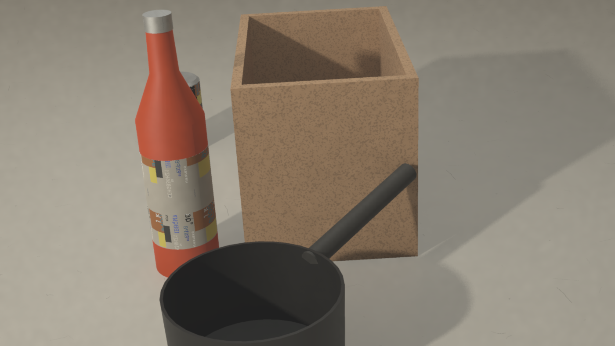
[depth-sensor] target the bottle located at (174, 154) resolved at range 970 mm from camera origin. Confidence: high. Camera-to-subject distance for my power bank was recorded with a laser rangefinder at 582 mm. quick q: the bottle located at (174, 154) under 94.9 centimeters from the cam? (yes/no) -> no
